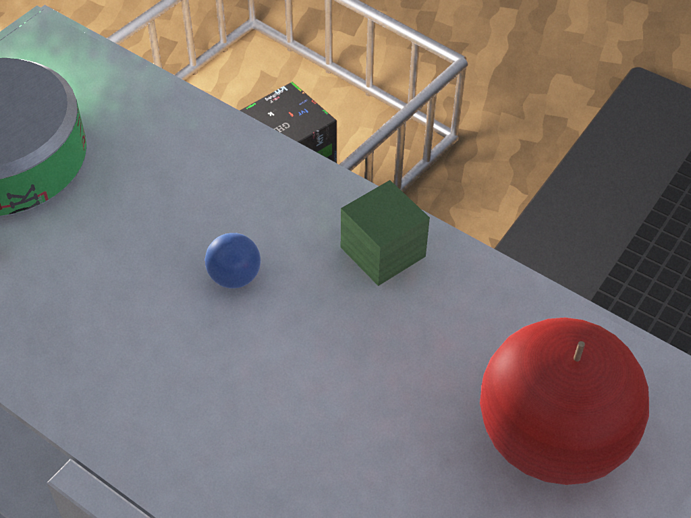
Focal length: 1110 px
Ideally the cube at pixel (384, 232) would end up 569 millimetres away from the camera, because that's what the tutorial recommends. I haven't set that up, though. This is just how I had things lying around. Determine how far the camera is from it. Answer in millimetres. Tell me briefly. 505 millimetres or so.
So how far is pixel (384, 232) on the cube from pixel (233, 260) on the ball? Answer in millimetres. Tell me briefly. Straight line: 70 millimetres.
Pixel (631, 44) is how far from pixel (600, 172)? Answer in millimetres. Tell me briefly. Roughly 210 millimetres.
